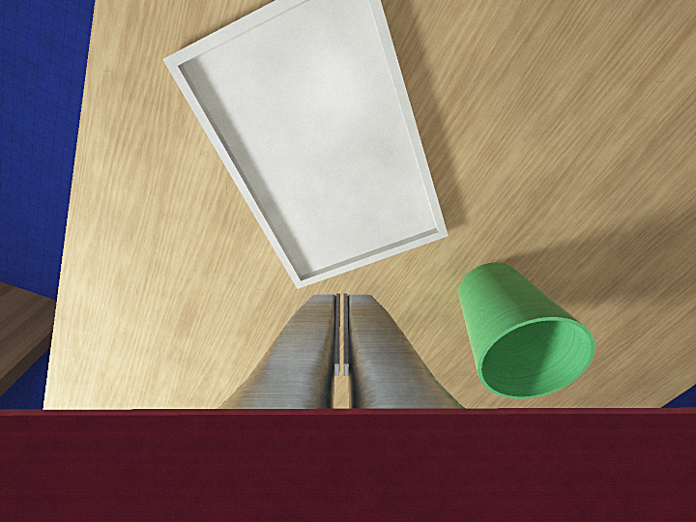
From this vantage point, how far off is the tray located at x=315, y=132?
Roughly 27.4 cm from the viewpoint.
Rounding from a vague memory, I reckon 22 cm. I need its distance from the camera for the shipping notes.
It's about 27.4 cm away.
